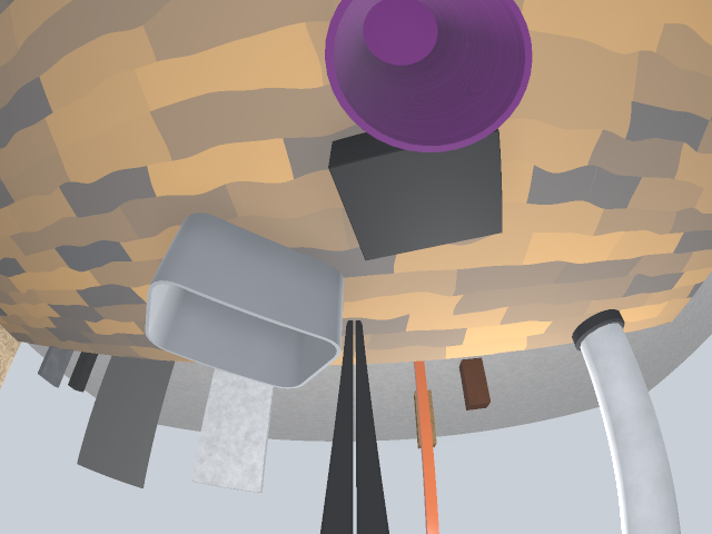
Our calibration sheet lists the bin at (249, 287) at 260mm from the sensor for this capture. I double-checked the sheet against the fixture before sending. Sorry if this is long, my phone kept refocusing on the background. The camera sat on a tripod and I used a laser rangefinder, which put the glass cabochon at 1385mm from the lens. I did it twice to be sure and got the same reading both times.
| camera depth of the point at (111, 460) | 1231mm. |
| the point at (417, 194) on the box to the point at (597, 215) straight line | 211mm. |
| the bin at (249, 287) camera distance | 260mm. |
